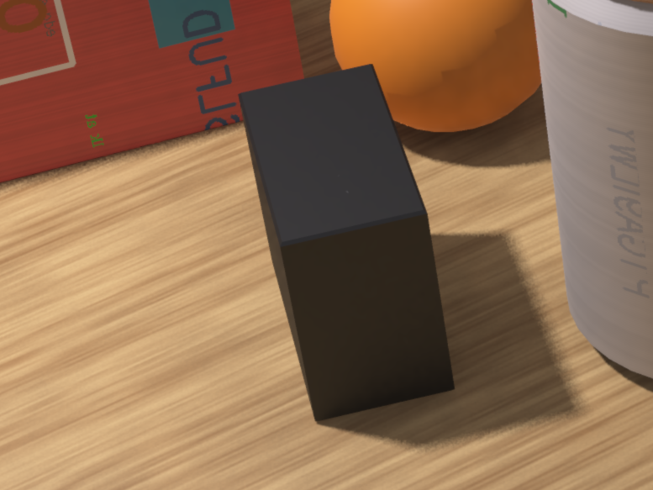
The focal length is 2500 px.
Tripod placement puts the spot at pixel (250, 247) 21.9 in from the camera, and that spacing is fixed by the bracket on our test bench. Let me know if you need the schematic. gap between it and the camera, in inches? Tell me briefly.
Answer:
The spot at pixel (250, 247) sits 21.9 in from the camera.
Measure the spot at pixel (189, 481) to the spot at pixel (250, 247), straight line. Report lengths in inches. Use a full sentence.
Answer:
Going straight from the spot at pixel (189, 481) to the spot at pixel (250, 247) covers 3 in.
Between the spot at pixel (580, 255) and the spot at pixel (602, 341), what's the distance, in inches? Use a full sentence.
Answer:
The direct distance between the spot at pixel (580, 255) and the spot at pixel (602, 341) works out to 0.8 in.
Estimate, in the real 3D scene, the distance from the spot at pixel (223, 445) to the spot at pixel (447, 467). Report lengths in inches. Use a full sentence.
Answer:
Measured point to point, the spot at pixel (223, 445) and the spot at pixel (447, 467) are 1.8 in apart.
